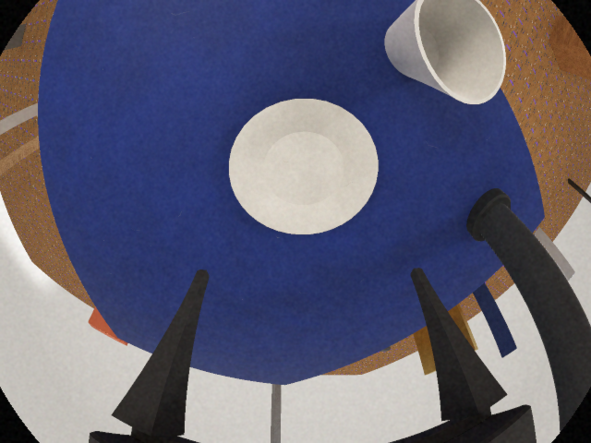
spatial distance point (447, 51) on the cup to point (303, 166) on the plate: 18.5 cm
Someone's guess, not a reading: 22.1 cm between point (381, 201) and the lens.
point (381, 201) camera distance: 22.6 cm
